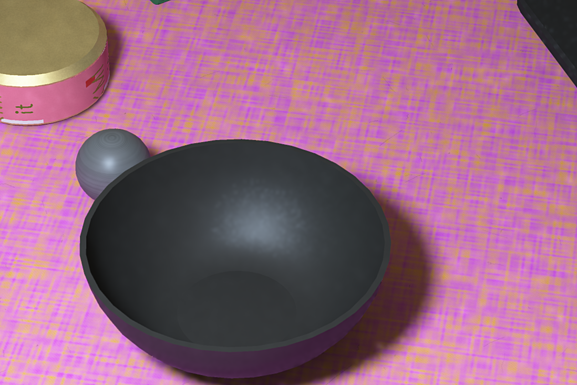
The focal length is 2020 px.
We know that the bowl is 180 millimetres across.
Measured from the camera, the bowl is 1266 millimetres away.
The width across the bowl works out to 180 millimetres.
